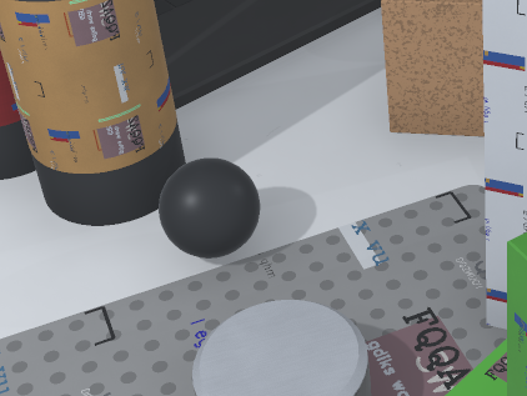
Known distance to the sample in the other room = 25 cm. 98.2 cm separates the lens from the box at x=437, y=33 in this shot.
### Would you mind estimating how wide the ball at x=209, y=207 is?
7.3 cm wide.

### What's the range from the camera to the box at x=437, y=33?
98.2 cm.

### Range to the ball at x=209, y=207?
The depth is 88.1 cm.

